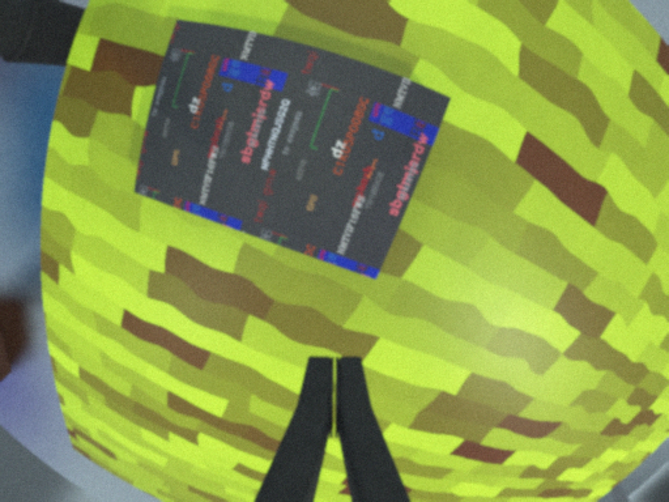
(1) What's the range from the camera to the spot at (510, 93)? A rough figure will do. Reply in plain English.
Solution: About 22 cm from the camera.
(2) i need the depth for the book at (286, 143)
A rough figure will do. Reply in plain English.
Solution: Maybe 22 cm.
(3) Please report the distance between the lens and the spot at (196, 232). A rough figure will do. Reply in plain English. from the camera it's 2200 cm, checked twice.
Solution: That 2200 cm doesn't fit this picture. I'd estimate 28 cm.
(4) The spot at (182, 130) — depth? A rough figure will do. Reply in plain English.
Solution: Estimated at 22 cm.
